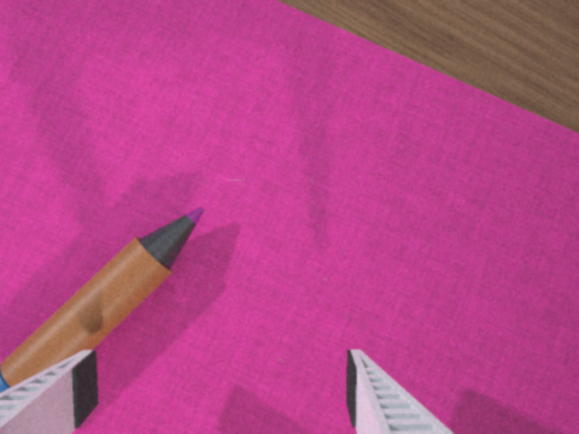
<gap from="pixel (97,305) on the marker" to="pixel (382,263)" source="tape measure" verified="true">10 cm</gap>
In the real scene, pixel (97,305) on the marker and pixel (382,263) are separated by 10 cm, point to point.
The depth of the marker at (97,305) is 15 cm.
